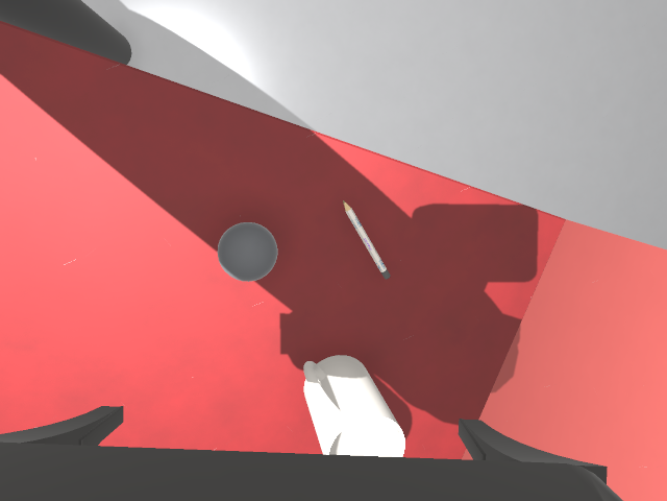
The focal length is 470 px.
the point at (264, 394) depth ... 526 mm
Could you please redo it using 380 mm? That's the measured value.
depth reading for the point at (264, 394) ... 380 mm
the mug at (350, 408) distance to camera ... 318 mm
